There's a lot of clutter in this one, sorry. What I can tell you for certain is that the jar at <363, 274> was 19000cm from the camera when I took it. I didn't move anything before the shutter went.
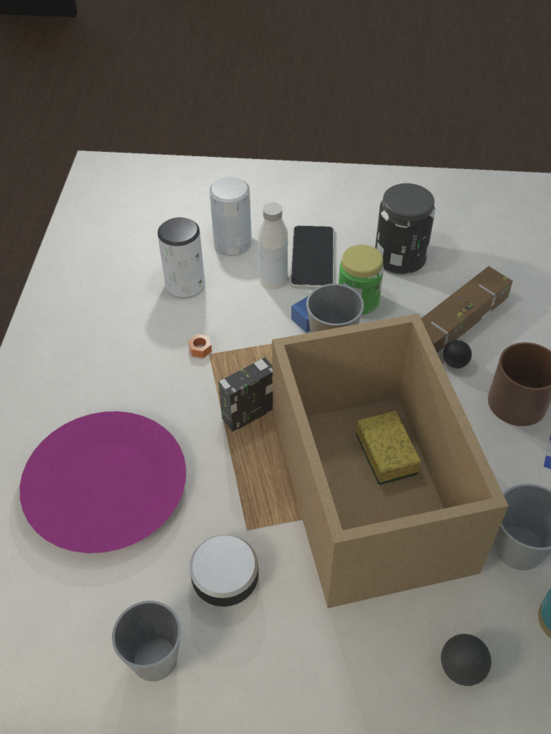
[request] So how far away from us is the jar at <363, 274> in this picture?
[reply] It looks closer to 126cm, so I'd double-check that 19000cm.
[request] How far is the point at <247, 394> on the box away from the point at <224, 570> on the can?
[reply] 24.8cm
